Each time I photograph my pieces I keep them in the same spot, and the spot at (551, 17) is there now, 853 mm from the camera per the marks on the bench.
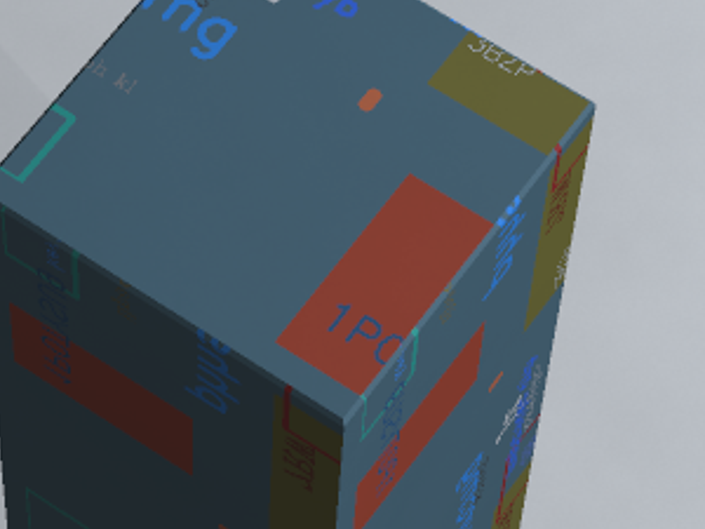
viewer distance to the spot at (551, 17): 853 mm
